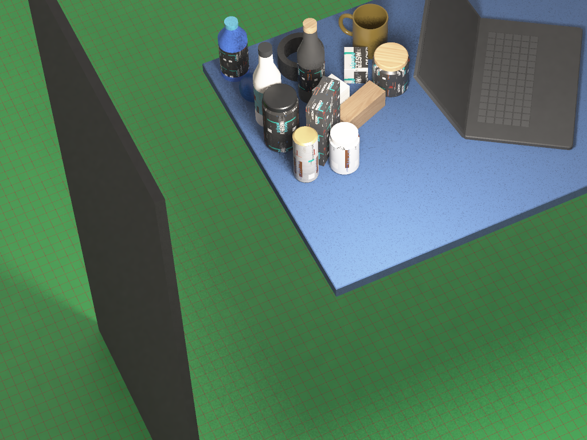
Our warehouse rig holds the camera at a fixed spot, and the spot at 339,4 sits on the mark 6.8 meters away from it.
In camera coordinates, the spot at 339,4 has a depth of 6.8 meters.
